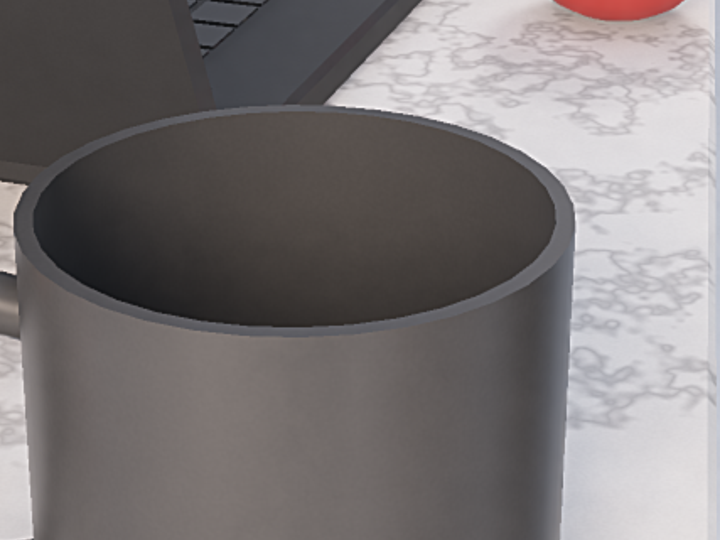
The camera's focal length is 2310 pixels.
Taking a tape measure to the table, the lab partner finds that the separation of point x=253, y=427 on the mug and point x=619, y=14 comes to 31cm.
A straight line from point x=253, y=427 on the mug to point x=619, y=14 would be 31cm long.
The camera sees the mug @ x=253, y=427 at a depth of 26.8cm.
